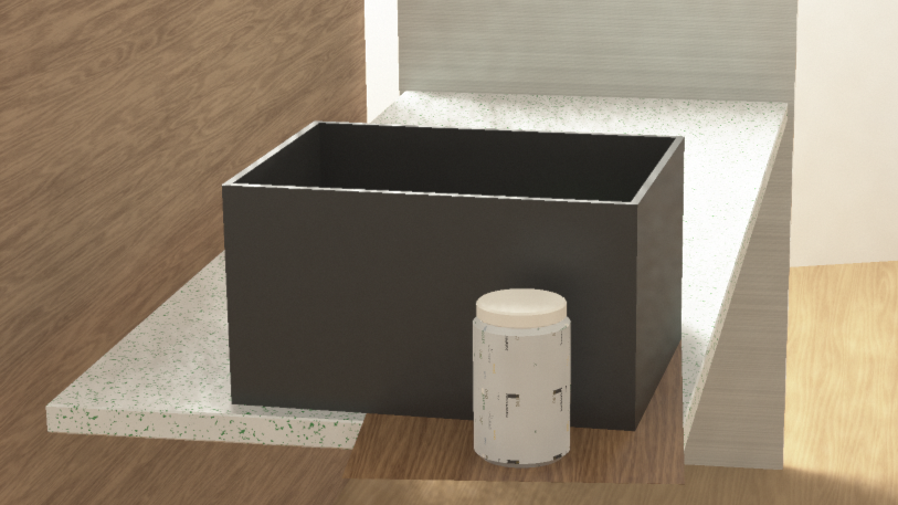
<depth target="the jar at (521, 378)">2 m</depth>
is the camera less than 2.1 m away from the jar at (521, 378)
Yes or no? yes
